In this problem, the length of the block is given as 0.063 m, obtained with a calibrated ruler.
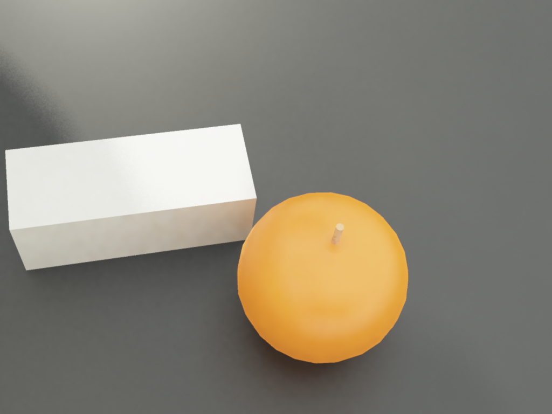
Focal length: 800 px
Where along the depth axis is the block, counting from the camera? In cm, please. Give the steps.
Physical span ≈ 6.3 cm (from the question)
Edges: (9, 211), (252, 183)
Apparent span = √((252 − 9)² + (211 − 183)²) = 245 px
Distance from the camera = focal length × physical span ÷ apparent span = 800 × 6.3 ÷ 245 = 20.6 cm
